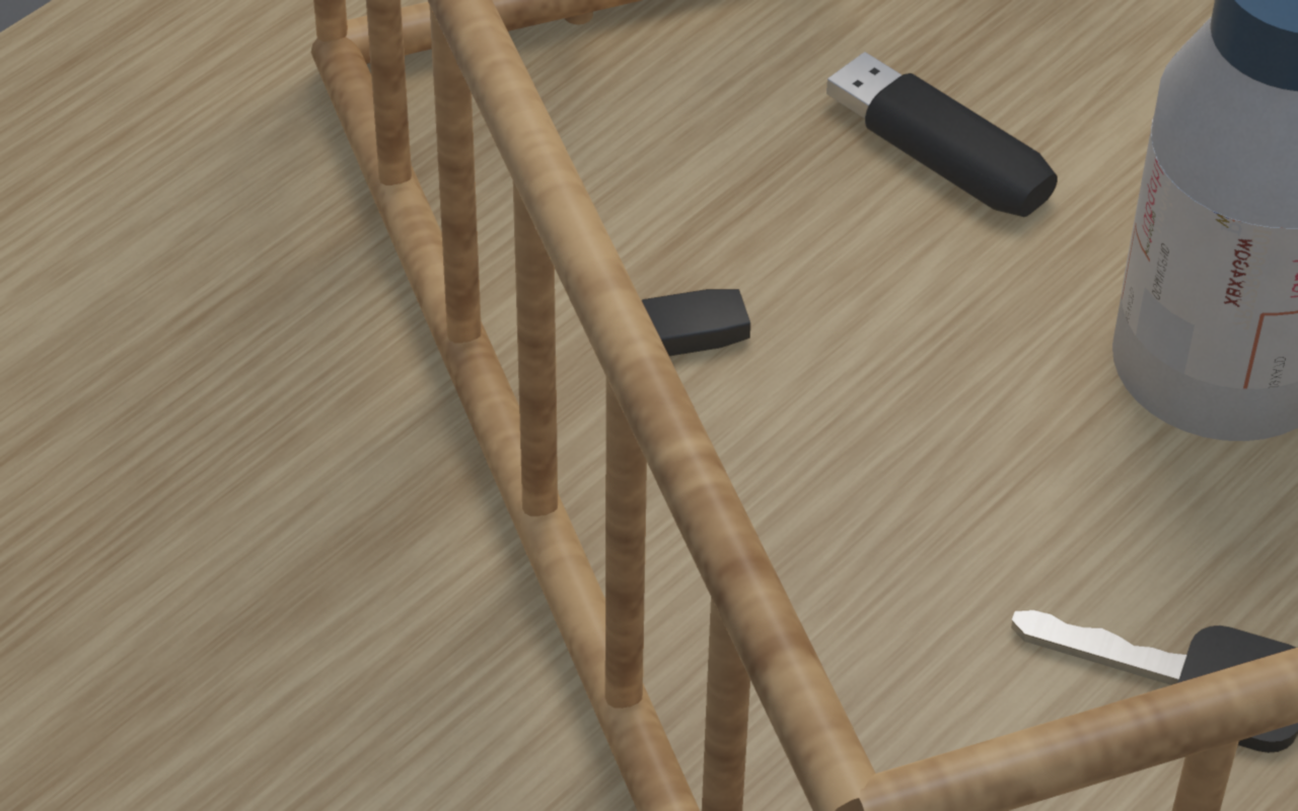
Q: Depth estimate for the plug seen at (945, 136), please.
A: The distance from the camera to the plug seen at (945, 136) is 632 millimeters.
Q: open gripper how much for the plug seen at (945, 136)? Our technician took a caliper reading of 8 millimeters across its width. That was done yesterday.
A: The width across the plug seen at (945, 136) works out to 8 millimeters.
